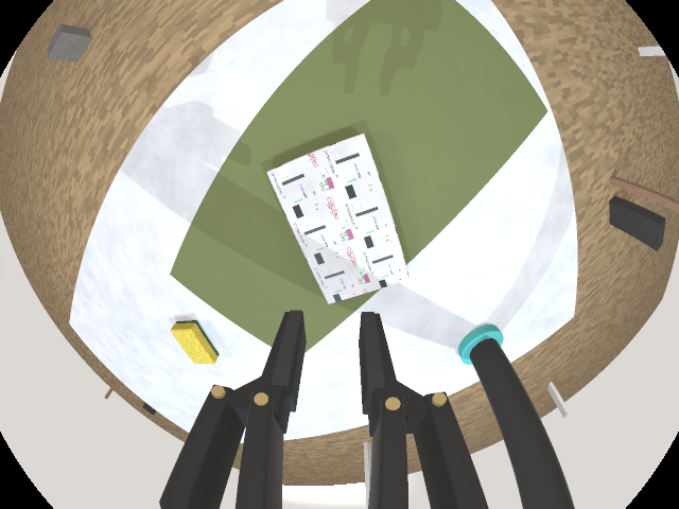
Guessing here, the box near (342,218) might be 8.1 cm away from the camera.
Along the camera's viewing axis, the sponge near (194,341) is 34.8 cm out.
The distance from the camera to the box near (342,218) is 25.6 cm.
